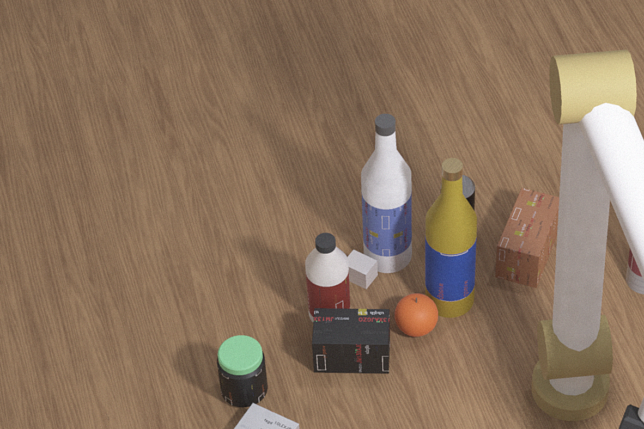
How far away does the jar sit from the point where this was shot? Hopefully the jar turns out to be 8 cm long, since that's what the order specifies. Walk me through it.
Actual size ≈ 10.8 cm
Endpoints: (237, 335), (247, 406)
Apparent size = √((247 − 237)² + (406 − 335)²) = 72 px
Focal length ≈ 1780 px
Distance = focal length × actual size / apparent size = 1780 × 10.8 / 72 = 267.0 cm
